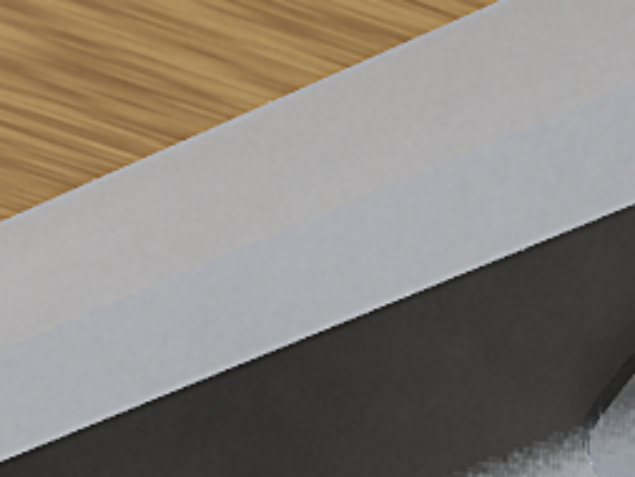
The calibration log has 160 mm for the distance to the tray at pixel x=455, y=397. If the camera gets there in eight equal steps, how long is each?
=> 20 mm
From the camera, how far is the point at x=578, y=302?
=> approx. 155 mm
